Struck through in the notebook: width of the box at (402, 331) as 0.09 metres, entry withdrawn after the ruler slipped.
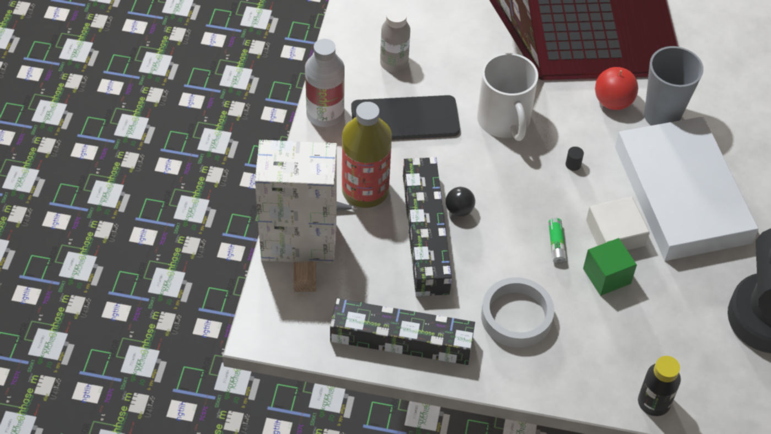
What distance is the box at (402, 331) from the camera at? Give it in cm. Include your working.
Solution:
Actual size ≈ 5.5 cm
Edge pixels: (397, 352), (405, 310)
Size in pixels = √((405 - 397)² + (352 - 310)²) = 43 px
Focal length ≈ 1430 px
Depth = focal length · actual size / size in pixels = 1430 · 5.5 / 43 = 182.9 cm
